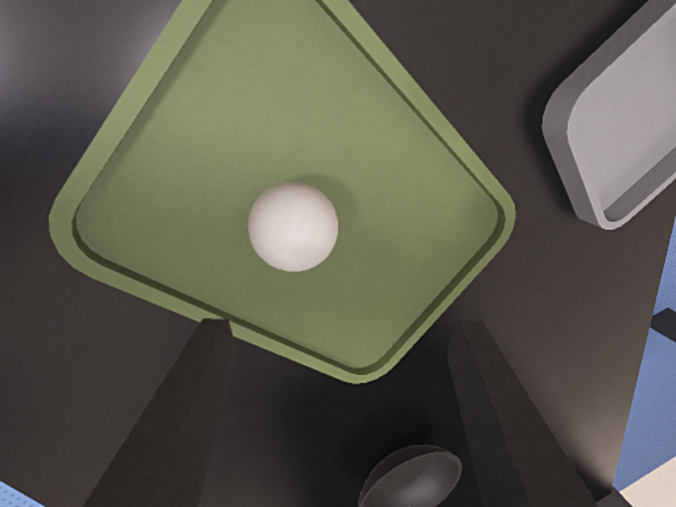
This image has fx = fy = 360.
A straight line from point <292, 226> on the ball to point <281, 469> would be 9.2 inches long.
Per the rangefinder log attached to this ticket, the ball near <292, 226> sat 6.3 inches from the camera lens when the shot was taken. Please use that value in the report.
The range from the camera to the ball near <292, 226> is 6.3 inches.
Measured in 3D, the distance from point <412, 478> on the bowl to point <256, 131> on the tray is 14.6 inches.
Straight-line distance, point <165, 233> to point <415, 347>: 8 inches.
